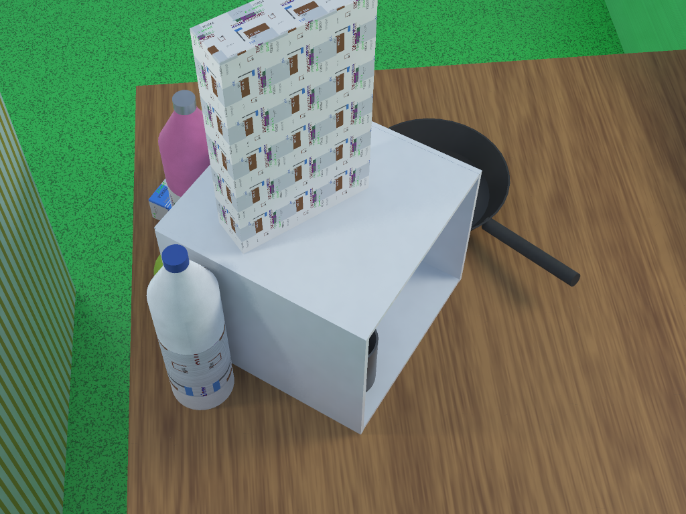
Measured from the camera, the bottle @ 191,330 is 121.1 cm away.
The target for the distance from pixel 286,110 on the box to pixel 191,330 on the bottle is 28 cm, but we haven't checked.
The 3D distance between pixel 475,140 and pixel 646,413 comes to 51.7 cm.
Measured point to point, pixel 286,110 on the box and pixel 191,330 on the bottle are 30.7 cm apart.
